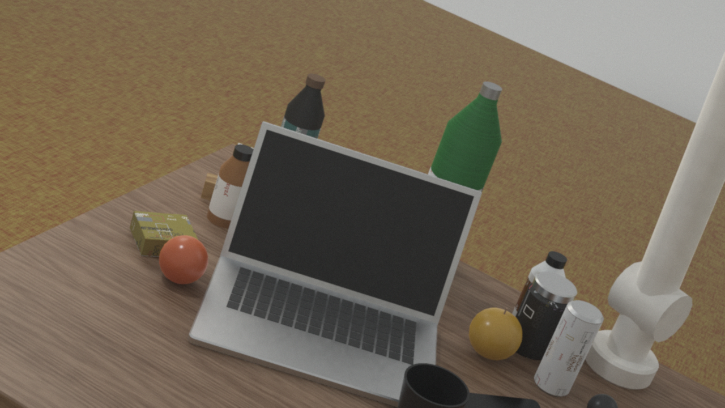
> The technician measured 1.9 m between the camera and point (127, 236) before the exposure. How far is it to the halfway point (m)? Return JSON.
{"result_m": 0.95}
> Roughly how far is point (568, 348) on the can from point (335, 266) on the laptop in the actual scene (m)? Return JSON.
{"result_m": 0.39}
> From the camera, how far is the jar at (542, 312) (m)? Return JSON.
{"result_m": 1.91}
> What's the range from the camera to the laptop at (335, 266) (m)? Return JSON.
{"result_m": 1.92}
